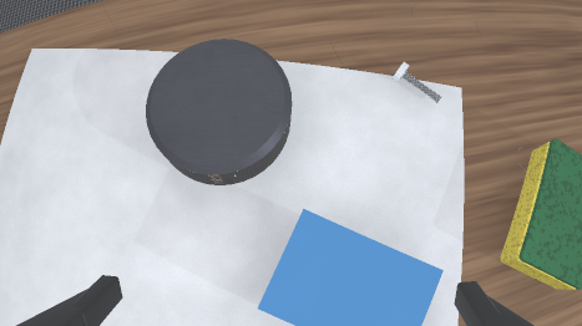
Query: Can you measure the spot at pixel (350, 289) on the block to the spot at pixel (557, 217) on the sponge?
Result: 144 millimeters
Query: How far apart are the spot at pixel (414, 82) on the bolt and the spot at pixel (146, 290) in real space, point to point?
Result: 216 millimeters
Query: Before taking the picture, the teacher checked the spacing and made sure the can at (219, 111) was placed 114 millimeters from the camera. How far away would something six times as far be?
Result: 684 millimeters
